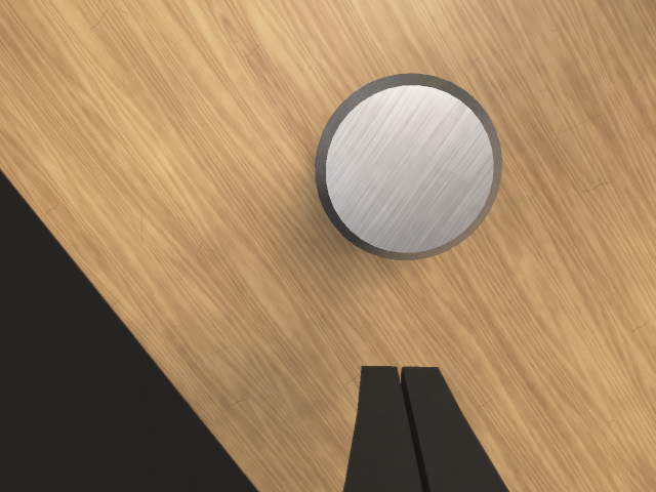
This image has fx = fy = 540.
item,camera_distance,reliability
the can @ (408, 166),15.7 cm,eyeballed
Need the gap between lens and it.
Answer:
18.6 cm or so.
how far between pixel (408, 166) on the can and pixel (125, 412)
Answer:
About 72.6 cm, straight-line.
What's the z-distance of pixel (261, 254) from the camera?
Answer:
Pixel (261, 254) sits about 32.3 cm away.
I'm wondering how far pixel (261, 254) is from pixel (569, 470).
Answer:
My estimate is 24.5 cm.
